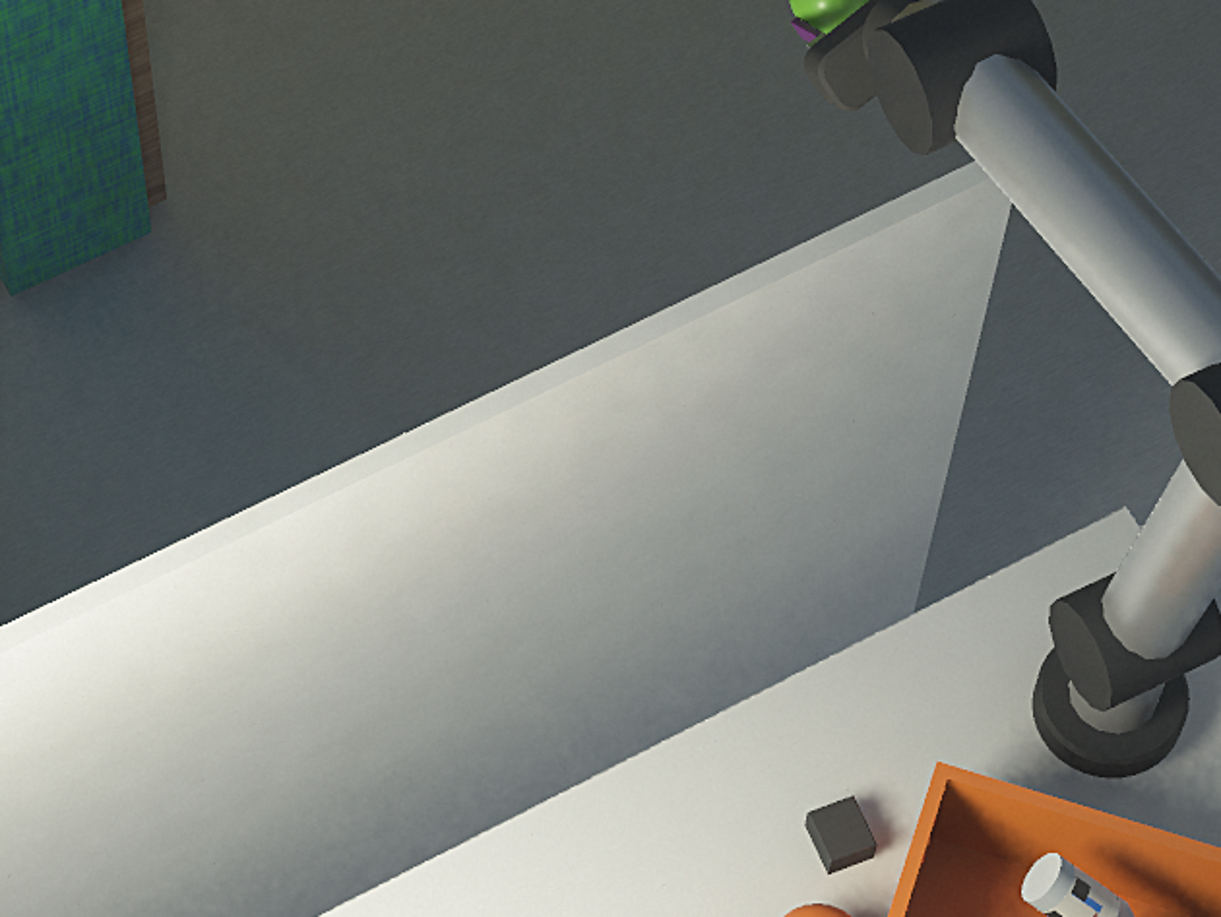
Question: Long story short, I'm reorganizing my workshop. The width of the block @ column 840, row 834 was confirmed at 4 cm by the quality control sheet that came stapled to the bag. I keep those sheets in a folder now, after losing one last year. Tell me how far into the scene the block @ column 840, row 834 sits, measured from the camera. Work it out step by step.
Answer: Real size = 4.0 cm (as stated)
Edge pixels: (815, 845), (867, 824)
Apparent size = sqrt((867 - 815)**2 + (845 - 824)**2) = 56 px
Focal length ~ 4010 px
Distance from the camera = focal length * real size / apparent size = 4010 * 4.0 / 56 = 286.4 cm
